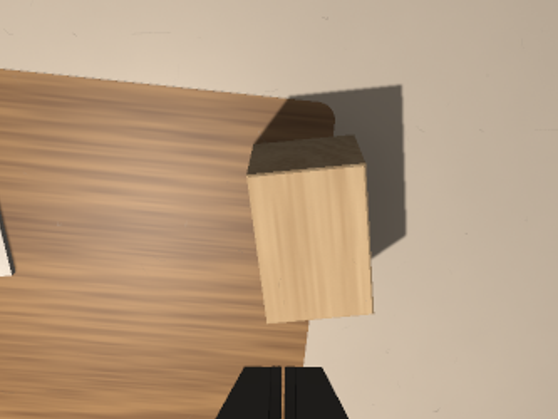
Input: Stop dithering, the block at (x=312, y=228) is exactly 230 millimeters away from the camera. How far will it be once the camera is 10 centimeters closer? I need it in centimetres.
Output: 13 centimeters.
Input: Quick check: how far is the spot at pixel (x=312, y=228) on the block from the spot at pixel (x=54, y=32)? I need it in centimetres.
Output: About 13.2 centimeters.
